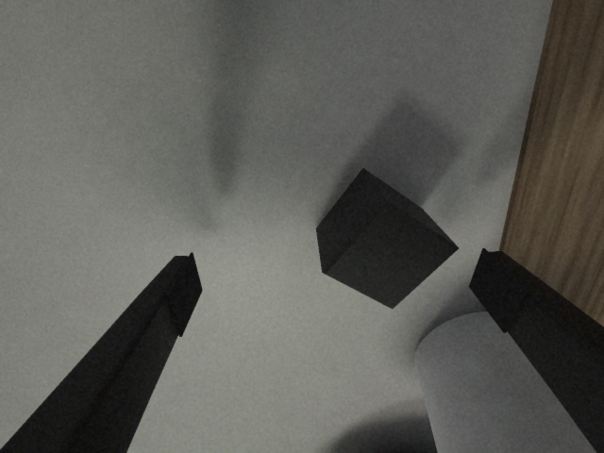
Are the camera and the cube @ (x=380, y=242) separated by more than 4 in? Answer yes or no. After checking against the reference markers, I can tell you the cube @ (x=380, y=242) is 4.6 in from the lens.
yes
